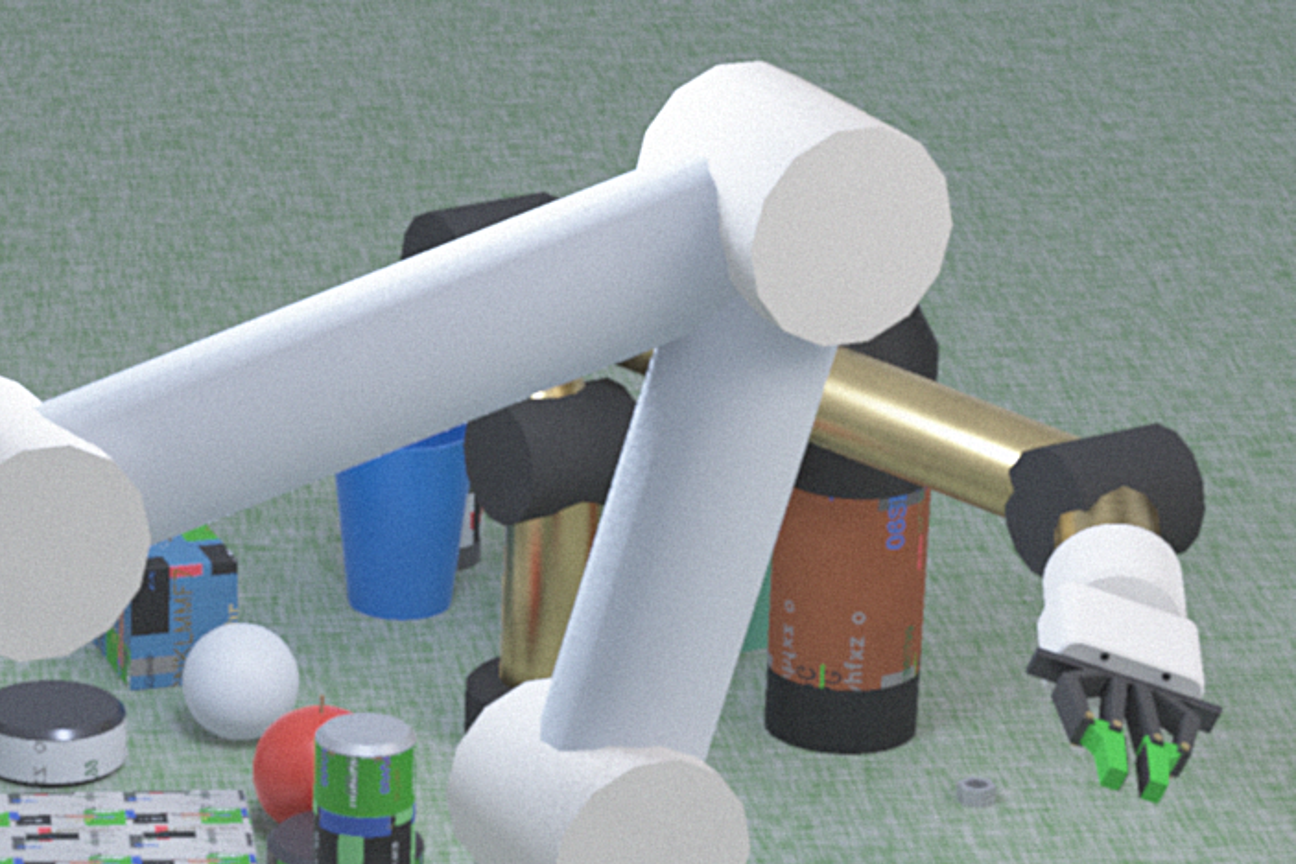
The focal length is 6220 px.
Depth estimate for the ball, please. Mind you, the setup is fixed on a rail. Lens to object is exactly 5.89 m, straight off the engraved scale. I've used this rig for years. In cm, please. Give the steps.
Depth = 589.0 cm, as given
No estimate is needed, so the answer is 589.0 cm.
